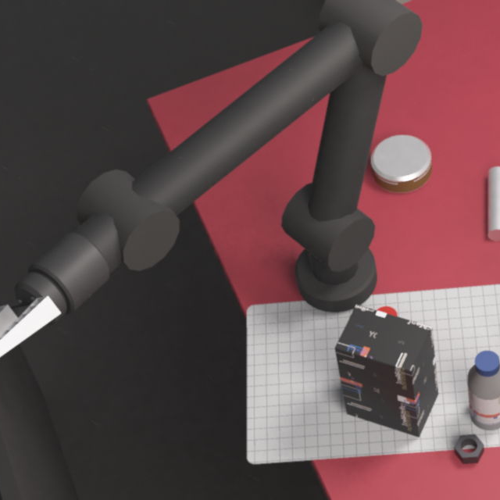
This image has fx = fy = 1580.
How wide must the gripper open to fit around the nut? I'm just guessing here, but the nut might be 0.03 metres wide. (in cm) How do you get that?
Distance from the camera ≈ 195.6 cm
Edges: (454, 449), (483, 449)
Size in the image = 483 − 454 = 29 px
Physical size = distance from the camera × size in the image / focal length = 195.6 × 29 / 1580 = 3.6 cm
